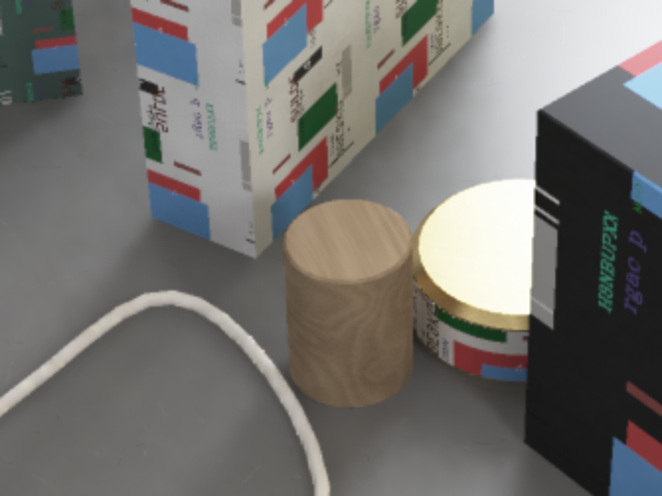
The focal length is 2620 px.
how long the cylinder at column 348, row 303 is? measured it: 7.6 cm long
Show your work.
Actual size = 7.6 cm (your figure)
There's nothing to calculate: the length is 7.6 cm.
